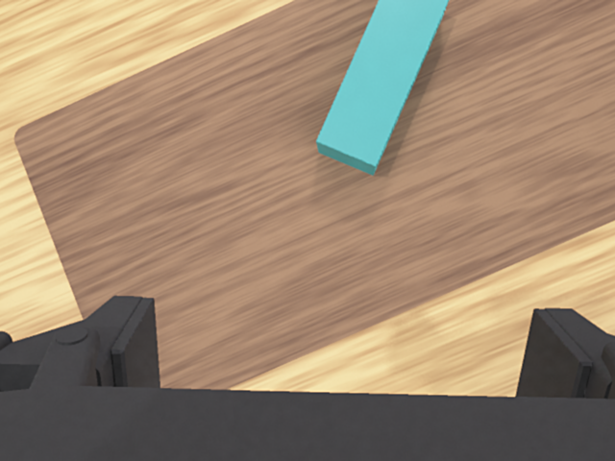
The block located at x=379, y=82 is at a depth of 36.3 centimetres.
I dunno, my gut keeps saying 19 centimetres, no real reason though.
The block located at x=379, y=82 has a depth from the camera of 36.3 centimetres.
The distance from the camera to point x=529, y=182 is 38.5 centimetres.
